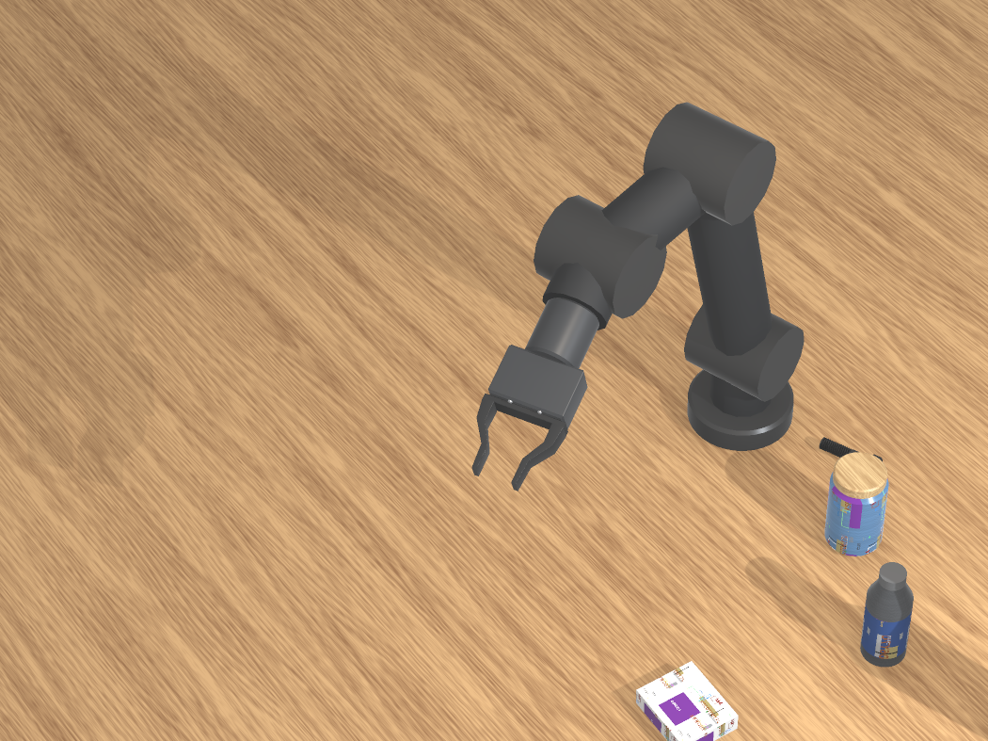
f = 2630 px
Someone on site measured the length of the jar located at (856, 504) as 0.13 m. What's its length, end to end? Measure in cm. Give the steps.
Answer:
Real span = 13.0 cm (from the question)
So the length is 13.0 cm.
